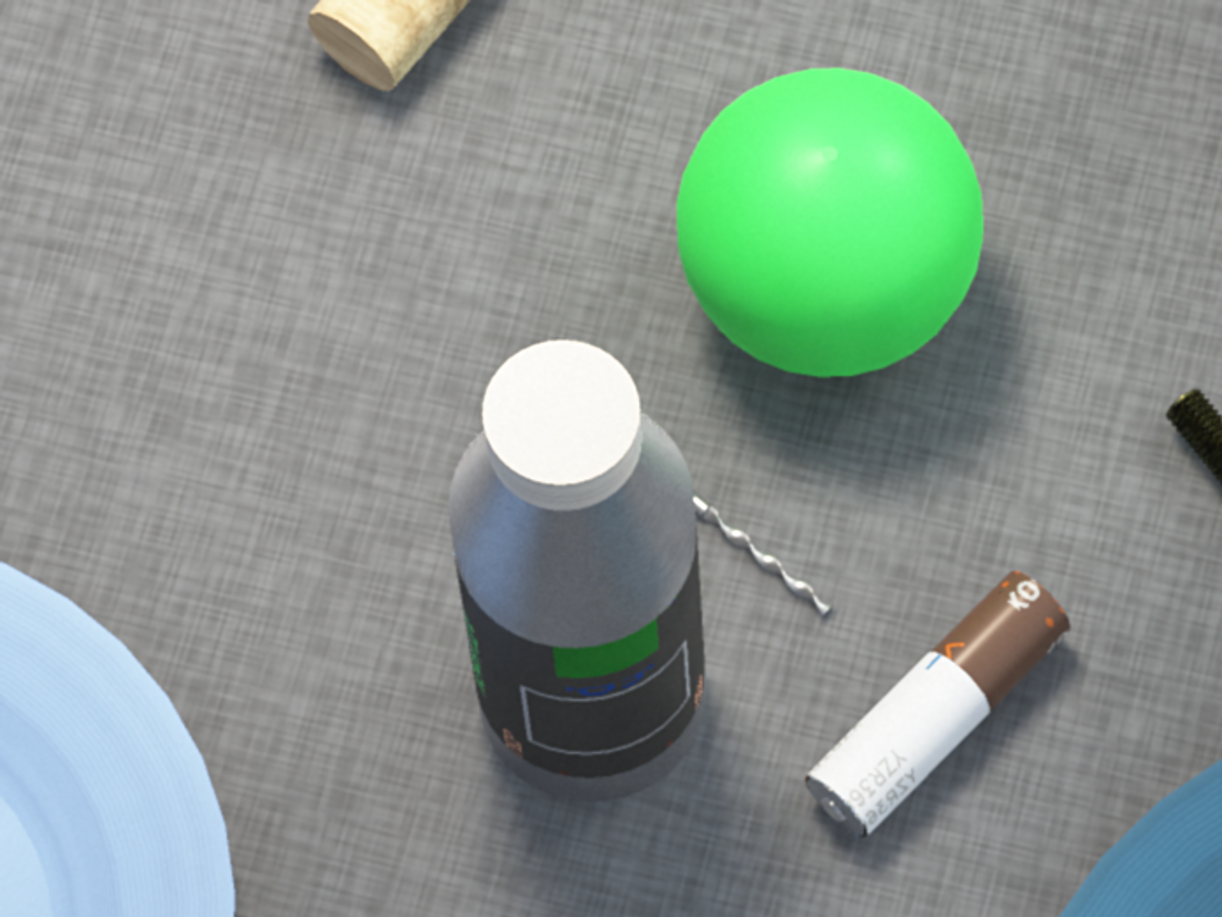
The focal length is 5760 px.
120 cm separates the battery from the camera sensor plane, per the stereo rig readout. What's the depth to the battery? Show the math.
Depth ≈ 120.0 cm (given)
Answer: 120.0 cm
